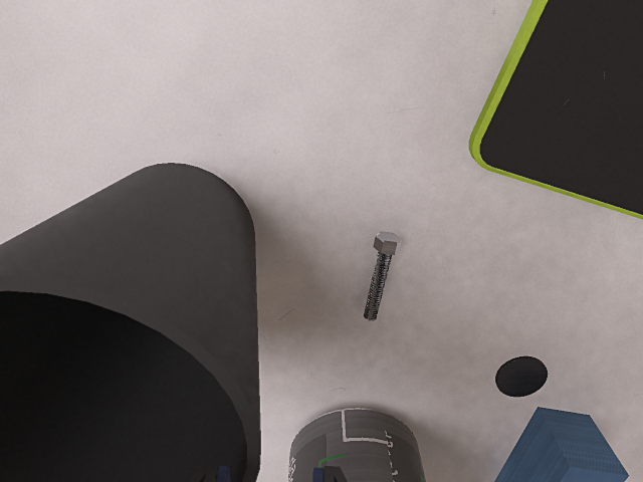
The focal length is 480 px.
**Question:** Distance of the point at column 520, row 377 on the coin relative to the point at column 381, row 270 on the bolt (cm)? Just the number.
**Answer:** 9.4

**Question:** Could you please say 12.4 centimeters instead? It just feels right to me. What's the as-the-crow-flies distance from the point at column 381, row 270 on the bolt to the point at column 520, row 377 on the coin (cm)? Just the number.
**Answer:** 9.4

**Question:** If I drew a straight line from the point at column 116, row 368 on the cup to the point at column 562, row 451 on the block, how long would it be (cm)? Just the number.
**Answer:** 19.3

